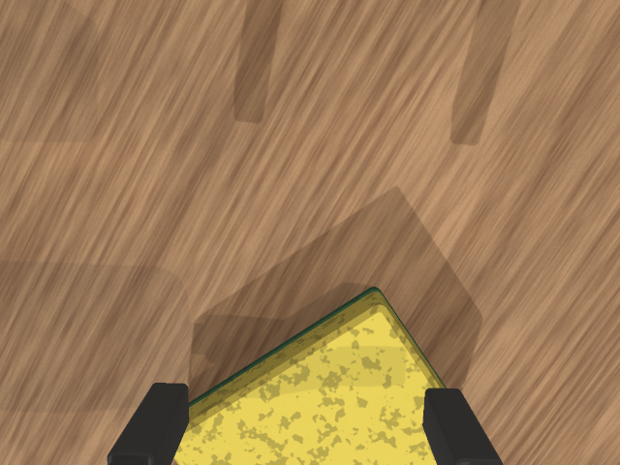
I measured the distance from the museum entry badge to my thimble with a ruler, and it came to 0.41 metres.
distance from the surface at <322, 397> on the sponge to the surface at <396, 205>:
0.075 metres.
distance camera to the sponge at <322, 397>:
0.168 metres.
